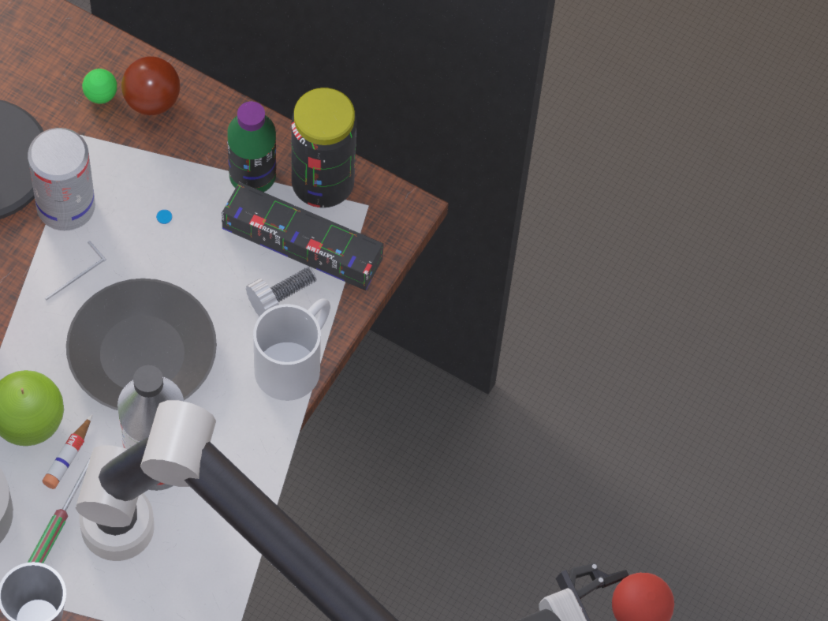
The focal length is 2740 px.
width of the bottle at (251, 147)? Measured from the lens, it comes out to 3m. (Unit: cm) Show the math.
Depth = 300.0 cm (given)
Edges: (228, 146), (275, 146)
Apparent span = 275 - 228 = 47 px
Physical span = depth * apparent span / focal length = 300.0 * 47 / 2740 = 5.1 cm
